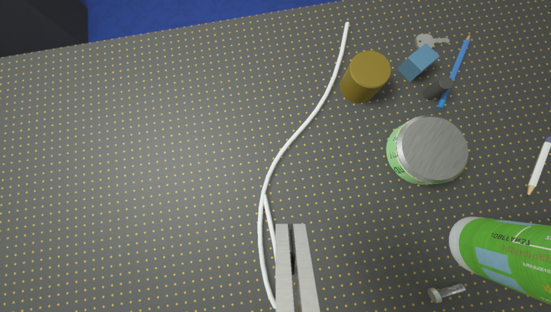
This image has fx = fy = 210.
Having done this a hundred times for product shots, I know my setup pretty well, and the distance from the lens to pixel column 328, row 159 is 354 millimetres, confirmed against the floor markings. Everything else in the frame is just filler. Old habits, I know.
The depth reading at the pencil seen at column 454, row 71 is 367 millimetres.
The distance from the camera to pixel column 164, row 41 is 400 millimetres.
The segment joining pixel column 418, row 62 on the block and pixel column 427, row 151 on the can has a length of 148 millimetres.
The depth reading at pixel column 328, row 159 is 354 millimetres.
